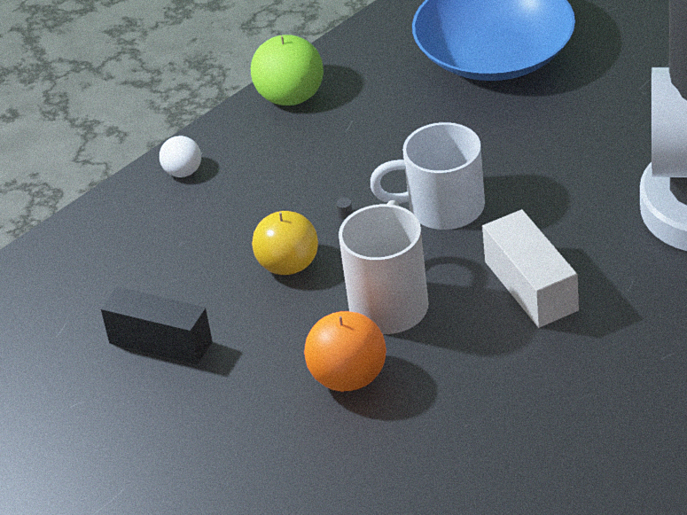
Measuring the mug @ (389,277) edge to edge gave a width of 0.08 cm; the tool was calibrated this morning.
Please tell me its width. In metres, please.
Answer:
It looks closer to 0.08 metres, so I'd double-check that 0.08 cm.
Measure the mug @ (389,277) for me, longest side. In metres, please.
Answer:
0.12 metres
